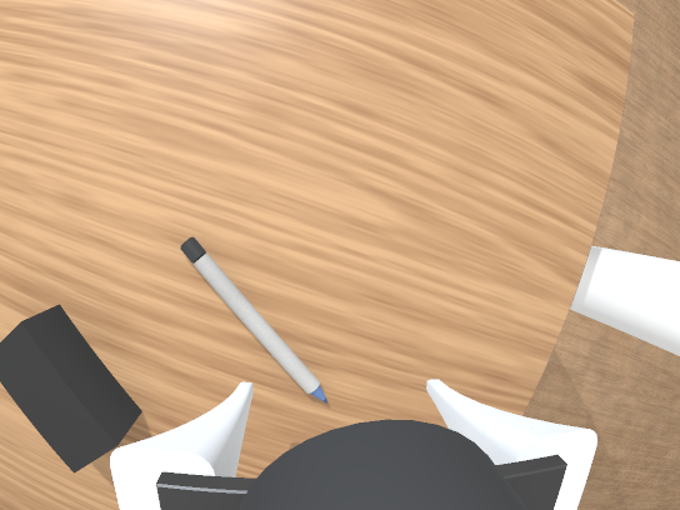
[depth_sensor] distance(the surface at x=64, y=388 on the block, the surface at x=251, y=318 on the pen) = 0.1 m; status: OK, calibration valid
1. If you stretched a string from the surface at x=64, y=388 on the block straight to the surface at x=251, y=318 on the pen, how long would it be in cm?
10 cm
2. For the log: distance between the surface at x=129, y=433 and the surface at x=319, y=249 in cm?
approx. 15.3 cm
